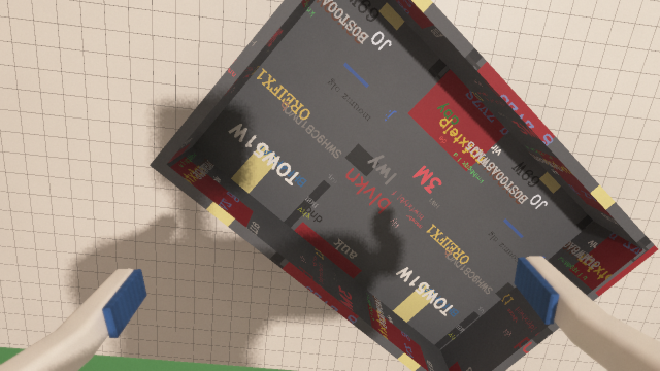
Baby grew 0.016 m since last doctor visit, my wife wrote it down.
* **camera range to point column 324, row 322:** 0.269 m
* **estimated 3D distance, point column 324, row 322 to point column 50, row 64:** 0.223 m
